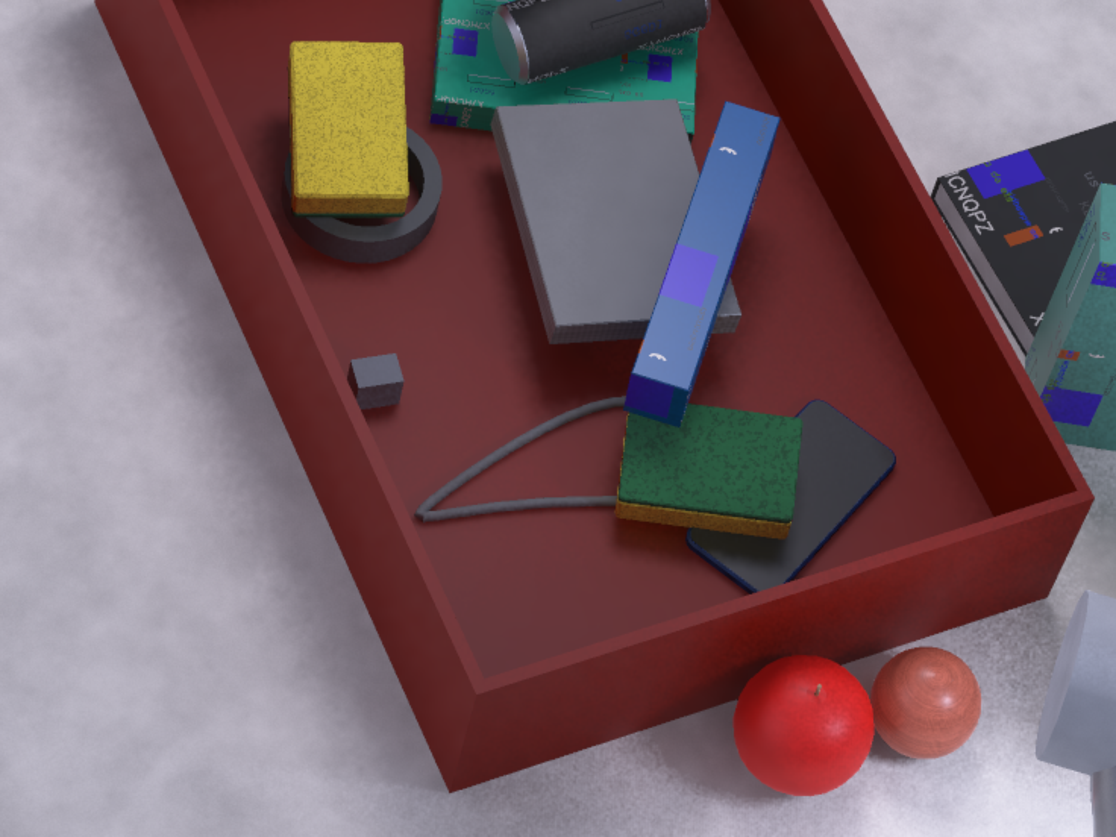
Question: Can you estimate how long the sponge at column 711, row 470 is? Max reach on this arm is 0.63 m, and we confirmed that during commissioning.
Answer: About 0.11 m, I think.

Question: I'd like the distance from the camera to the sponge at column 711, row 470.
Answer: It's about 2.57 m away.

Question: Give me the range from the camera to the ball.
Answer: Somewhere near 2.49 m.

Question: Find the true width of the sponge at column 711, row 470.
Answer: About 0.07 m.

